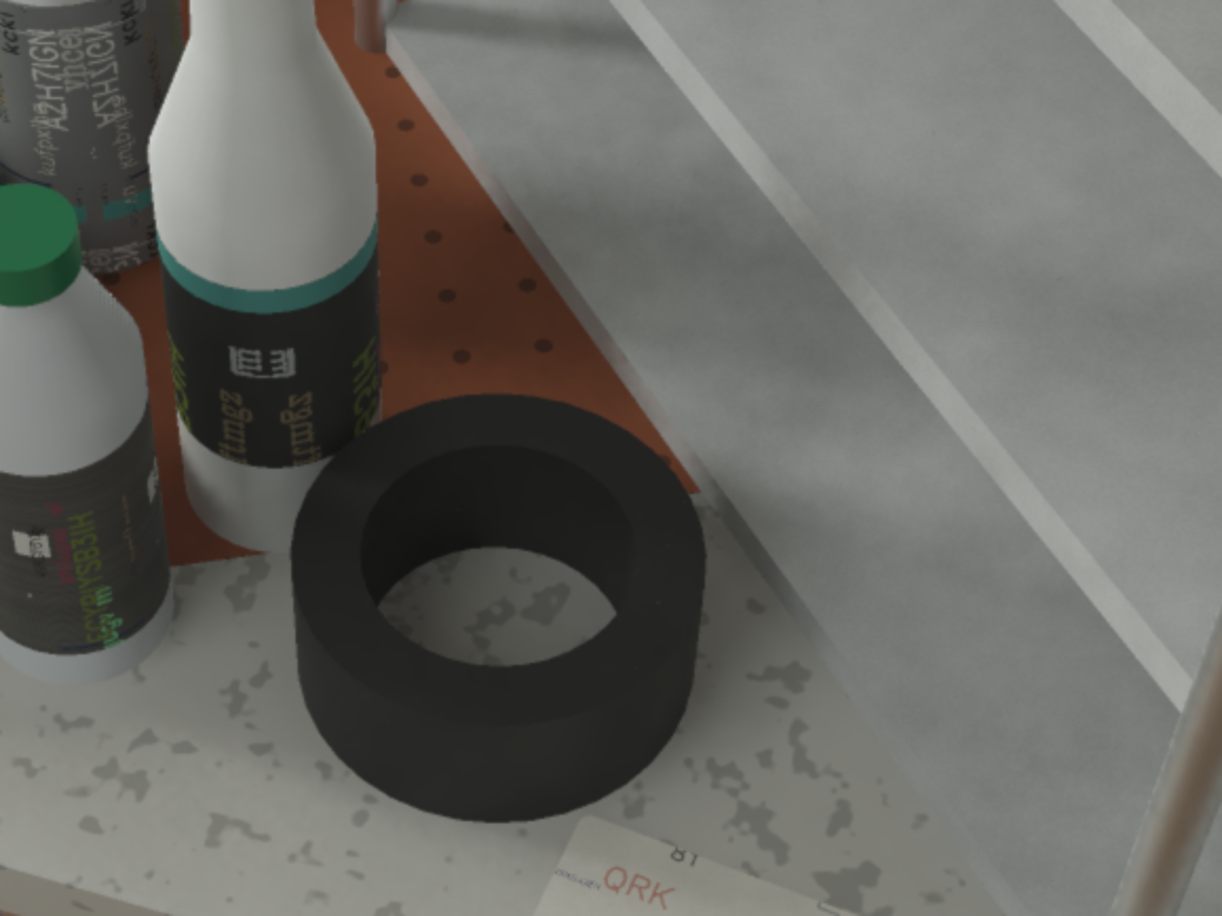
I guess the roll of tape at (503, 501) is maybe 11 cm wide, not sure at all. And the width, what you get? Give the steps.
Depth: about 77.4 cm
Opposite edges: (294, 607), (701, 607)
Span in pixels = 701 - 294 = 407 px
Focal length: about 2860 px
True span = depth * span in pixels / focal length = 77.4 * 407 / 2860 = 11.0 cm
